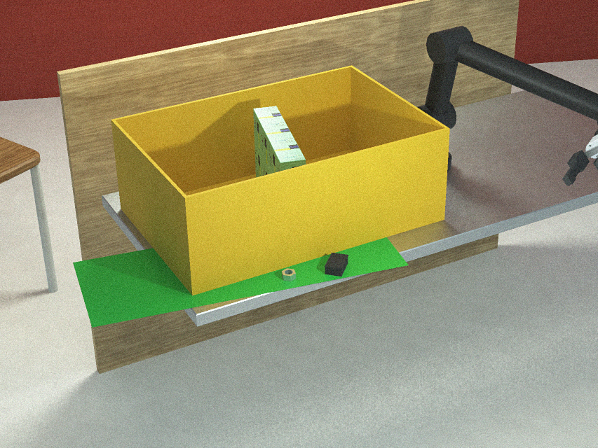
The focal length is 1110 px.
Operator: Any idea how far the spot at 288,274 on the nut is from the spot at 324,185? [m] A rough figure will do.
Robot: 0.2
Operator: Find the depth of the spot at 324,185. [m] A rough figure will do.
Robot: 2.2
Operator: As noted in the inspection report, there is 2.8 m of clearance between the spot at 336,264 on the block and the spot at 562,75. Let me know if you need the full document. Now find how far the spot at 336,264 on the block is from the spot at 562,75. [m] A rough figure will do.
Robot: 2.8
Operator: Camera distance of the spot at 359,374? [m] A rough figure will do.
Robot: 3
